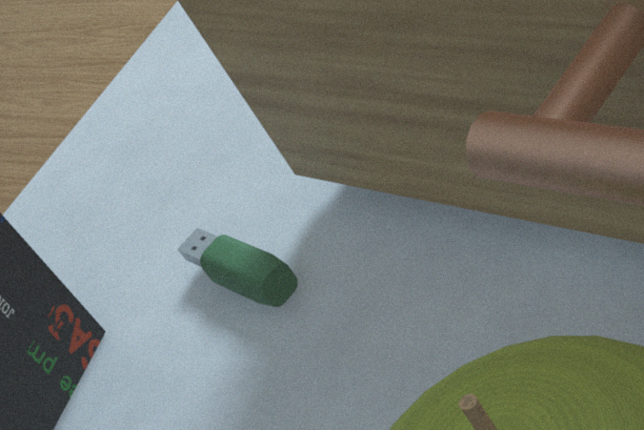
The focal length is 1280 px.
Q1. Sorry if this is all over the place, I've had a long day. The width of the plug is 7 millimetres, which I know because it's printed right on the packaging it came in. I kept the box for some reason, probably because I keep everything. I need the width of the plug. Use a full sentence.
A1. The physical width of the plug comes out to 7 millimetres.

